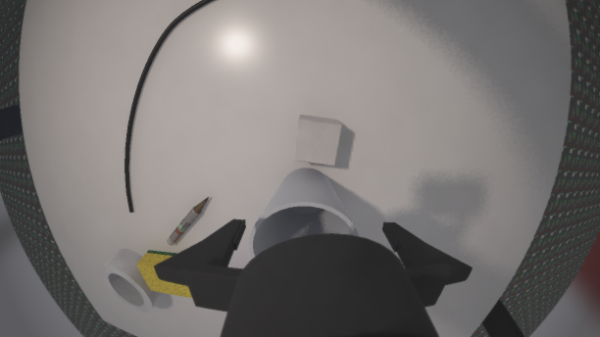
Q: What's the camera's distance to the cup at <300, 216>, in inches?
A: Seen from the camera, the cup at <300, 216> lies at a depth of 9.8 inches.
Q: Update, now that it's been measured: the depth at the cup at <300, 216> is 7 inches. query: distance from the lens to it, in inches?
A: The z-distance from the camera to the cup at <300, 216> is 7 inches.
